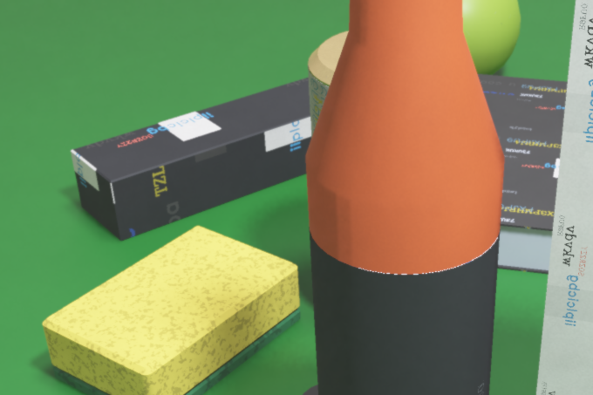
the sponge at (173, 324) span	10.3cm.
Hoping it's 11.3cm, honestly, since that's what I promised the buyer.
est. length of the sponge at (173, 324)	10.3cm.
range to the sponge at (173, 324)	43.1cm.
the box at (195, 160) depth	54.6cm.
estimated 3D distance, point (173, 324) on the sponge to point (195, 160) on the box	14.3cm.
